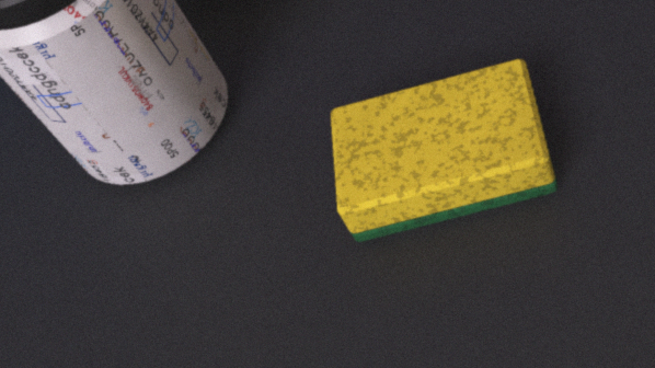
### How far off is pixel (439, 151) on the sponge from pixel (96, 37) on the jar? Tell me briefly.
About 145 mm, straight-line.

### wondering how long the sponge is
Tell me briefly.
Approximately 88 mm.

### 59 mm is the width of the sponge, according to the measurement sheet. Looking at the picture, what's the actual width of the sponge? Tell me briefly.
59 mm

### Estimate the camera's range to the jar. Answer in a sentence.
The camera is 402 mm from the jar.

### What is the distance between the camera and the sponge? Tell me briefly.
Depth: 409 mm.

